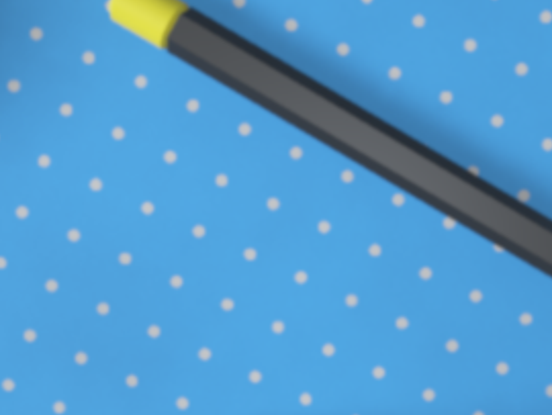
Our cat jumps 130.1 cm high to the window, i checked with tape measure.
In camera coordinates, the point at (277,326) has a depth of 16.2 cm.
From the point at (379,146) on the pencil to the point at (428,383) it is 5.6 cm.
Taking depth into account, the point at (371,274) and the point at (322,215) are 1.7 cm apart.
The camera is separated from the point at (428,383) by 15.9 cm.
